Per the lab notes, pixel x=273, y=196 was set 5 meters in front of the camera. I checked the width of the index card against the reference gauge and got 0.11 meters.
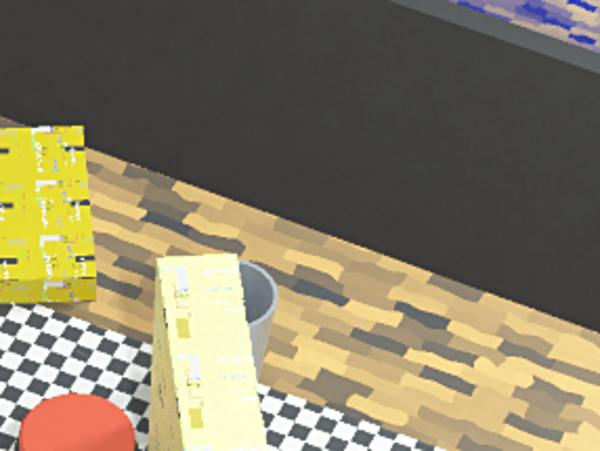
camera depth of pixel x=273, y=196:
5 meters.
